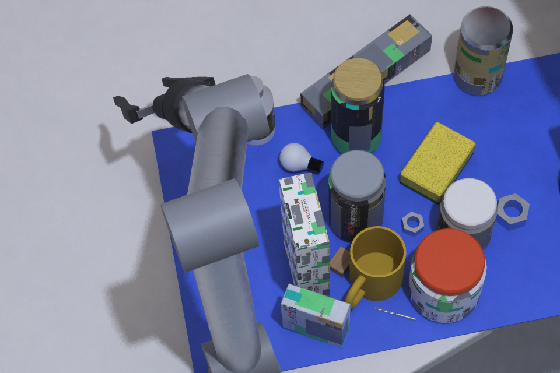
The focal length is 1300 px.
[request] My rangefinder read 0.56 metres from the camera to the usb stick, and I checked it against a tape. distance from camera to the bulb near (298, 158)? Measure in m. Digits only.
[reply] 1.68
